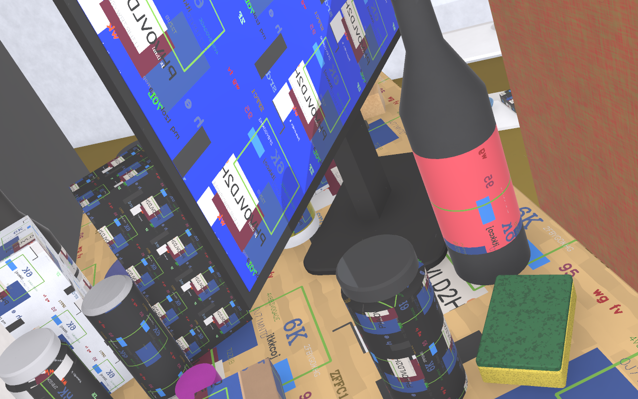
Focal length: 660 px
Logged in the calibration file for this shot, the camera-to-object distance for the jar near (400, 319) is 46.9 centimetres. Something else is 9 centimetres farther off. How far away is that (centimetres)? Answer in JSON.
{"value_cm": 55.9}

